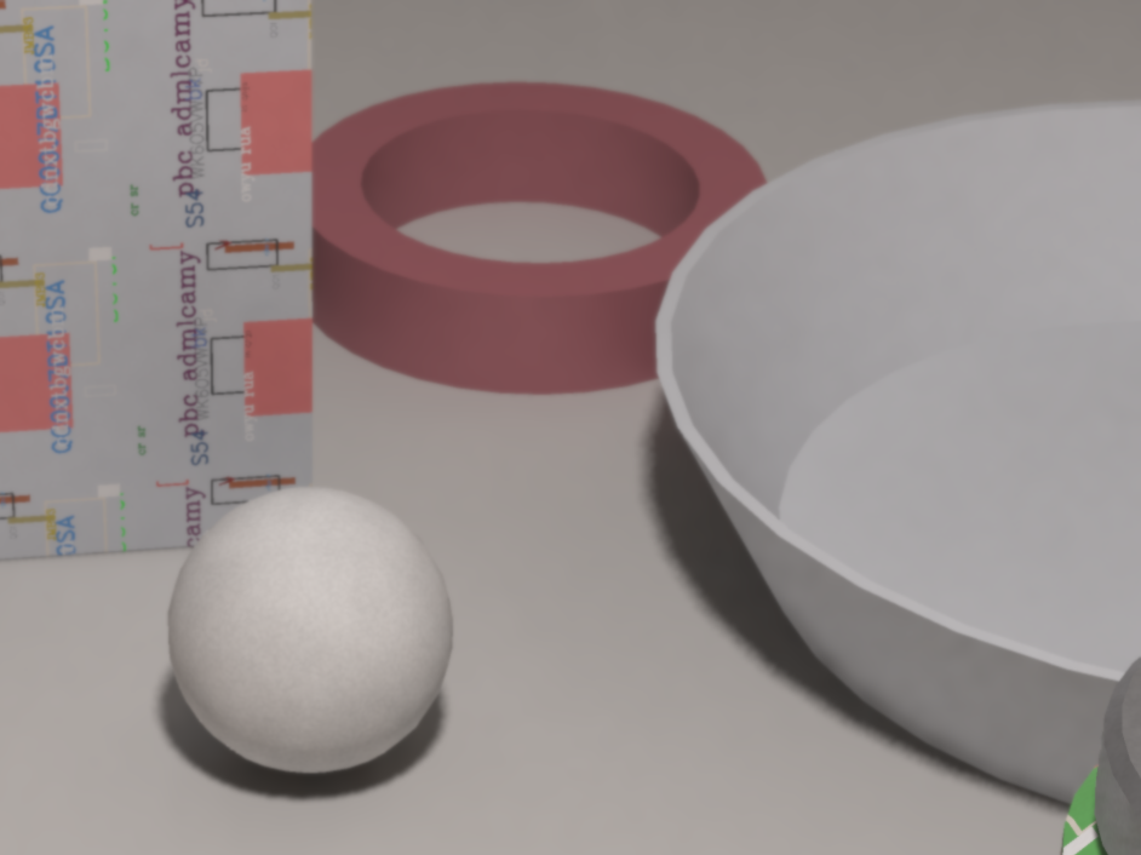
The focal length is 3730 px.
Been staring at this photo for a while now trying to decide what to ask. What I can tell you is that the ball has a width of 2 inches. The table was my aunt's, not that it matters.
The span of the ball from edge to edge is 2 inches.
